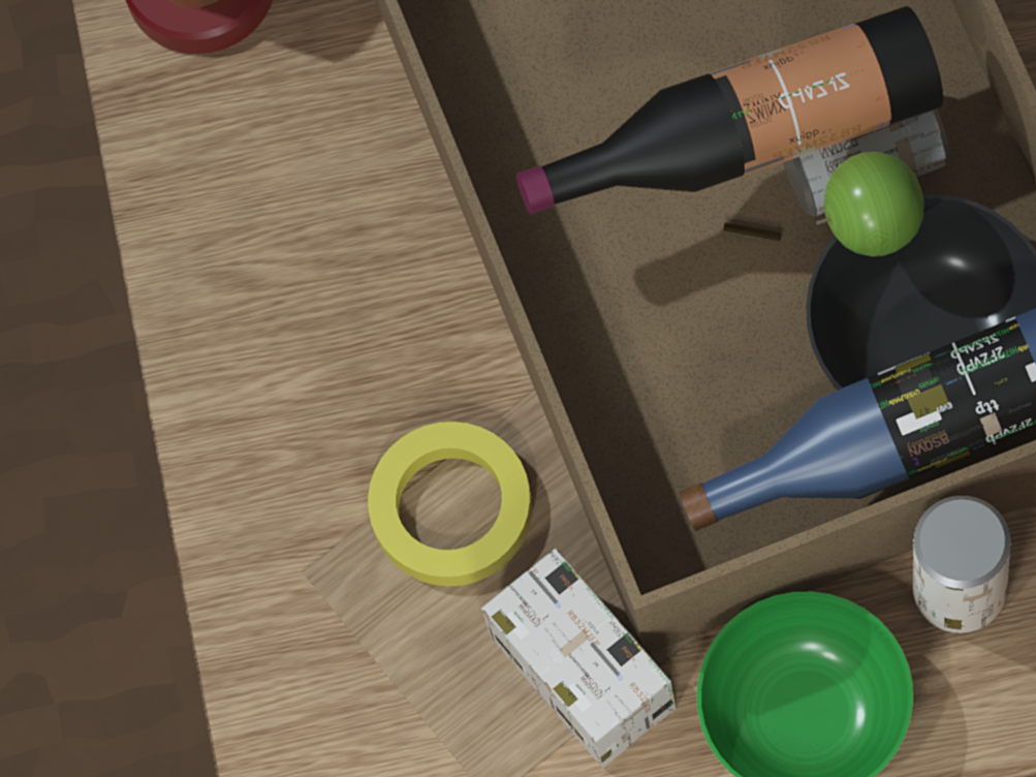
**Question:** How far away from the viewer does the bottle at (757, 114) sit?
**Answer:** 324 cm

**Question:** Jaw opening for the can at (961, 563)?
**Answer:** 6 cm

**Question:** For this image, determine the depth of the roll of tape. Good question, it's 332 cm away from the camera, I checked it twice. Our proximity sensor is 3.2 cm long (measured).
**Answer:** 332 cm

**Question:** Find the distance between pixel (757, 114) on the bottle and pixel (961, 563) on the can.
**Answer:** 35 cm

